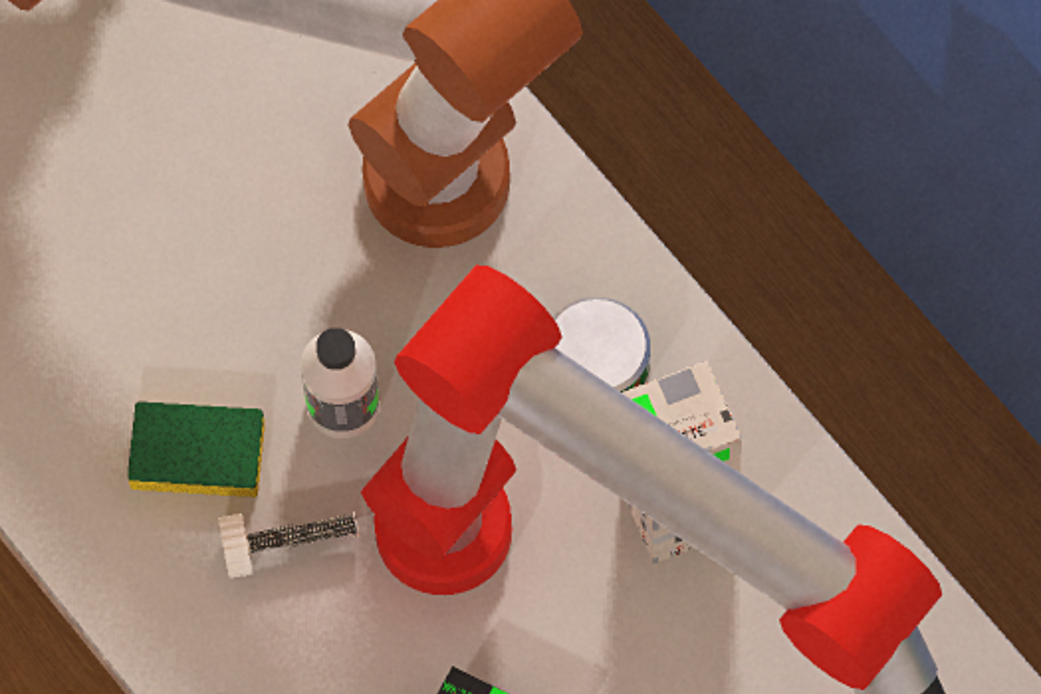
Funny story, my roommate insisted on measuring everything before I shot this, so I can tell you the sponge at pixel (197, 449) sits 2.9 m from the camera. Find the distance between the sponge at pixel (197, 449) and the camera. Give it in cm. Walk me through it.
Distance from the camera ≈ 290.0 cm (from the question)
So the depth is 290.0 cm.
